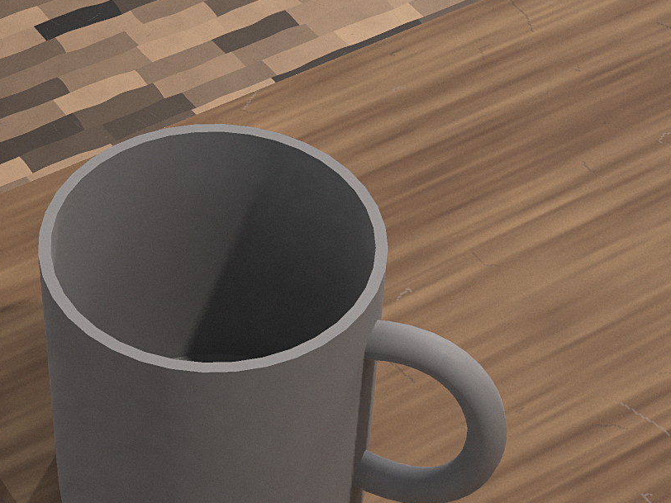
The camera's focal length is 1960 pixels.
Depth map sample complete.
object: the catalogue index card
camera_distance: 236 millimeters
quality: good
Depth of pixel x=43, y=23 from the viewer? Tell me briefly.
The camera is separated from pixel x=43, y=23 by 1917 millimeters.
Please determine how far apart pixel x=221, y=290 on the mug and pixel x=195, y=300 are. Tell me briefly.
The Euclidean distance from pixel x=221, y=290 on the mug to pixel x=195, y=300 measures 8 millimeters.
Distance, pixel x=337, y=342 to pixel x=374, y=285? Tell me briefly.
The distance from pixel x=337, y=342 to pixel x=374, y=285 is 19 millimeters.
